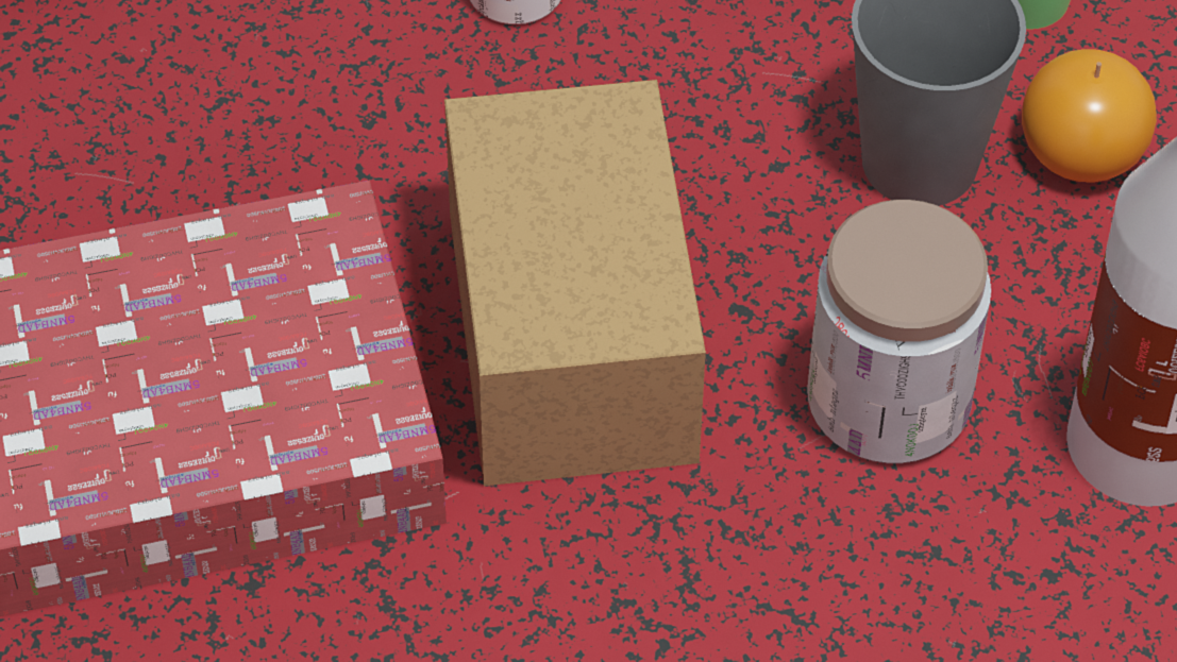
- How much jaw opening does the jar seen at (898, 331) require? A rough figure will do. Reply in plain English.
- The jar seen at (898, 331) measures 8 centimetres across.
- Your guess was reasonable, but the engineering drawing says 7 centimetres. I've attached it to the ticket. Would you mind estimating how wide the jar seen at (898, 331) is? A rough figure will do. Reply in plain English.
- The physical width of the jar seen at (898, 331) comes out to 7 centimetres.
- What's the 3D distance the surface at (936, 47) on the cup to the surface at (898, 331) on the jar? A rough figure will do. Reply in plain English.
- A string stretched from the surface at (936, 47) on the cup to the surface at (898, 331) on the jar would measure 20 centimetres.
